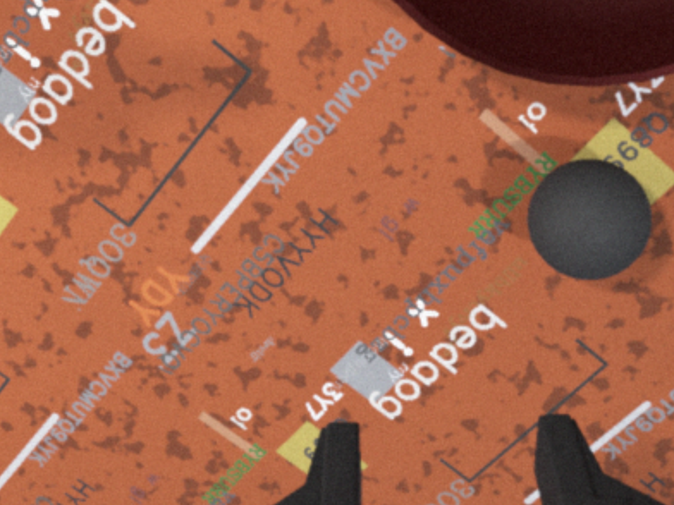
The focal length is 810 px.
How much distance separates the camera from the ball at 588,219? 25.9 centimetres.
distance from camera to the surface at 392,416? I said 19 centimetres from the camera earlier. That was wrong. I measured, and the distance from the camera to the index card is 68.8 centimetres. 35.4 centimetres.
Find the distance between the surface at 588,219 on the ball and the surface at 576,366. 9.3 centimetres.
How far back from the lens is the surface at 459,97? 28.9 centimetres.
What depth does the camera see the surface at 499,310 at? 32.4 centimetres.
